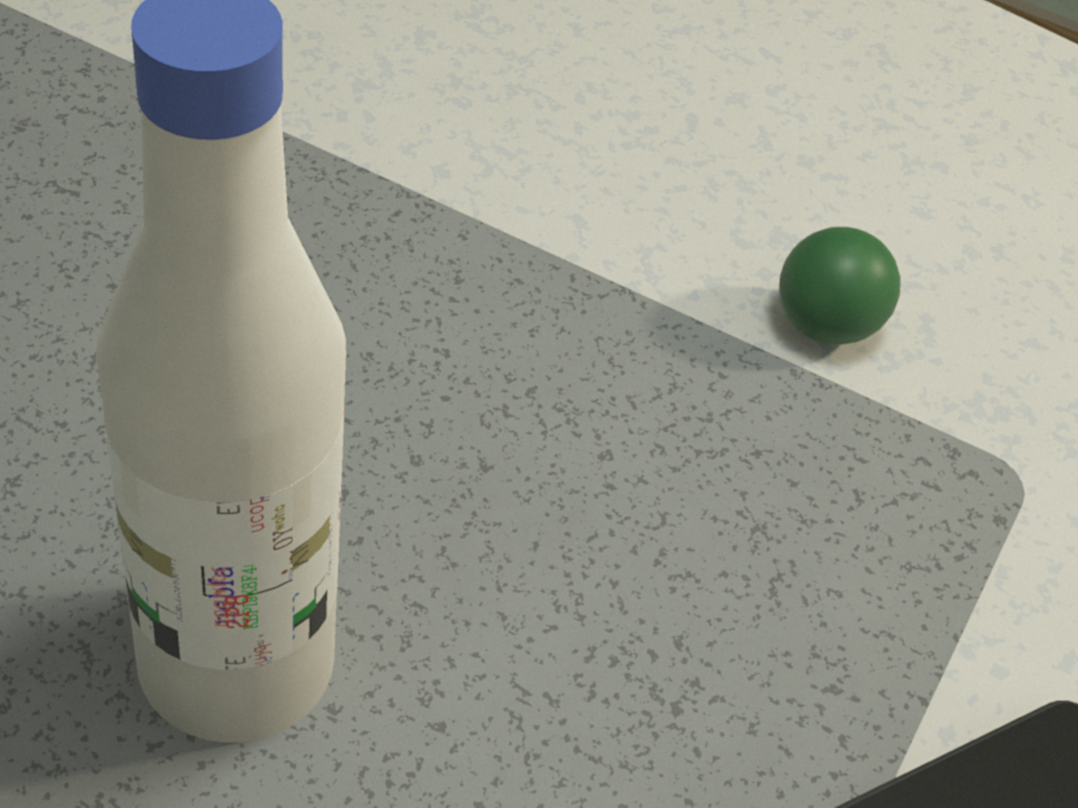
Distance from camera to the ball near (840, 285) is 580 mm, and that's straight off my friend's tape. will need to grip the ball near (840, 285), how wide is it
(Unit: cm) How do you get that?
Depth = 58.0 cm (given)
Edge pixels: (779, 285), (899, 285)
Size in the image = 899 − 779 = 120 px
Focal length ≈ 1620 px
Physical size = depth × size in the image / focal length = 58.0 × 120 / 1620 = 4.3 cm
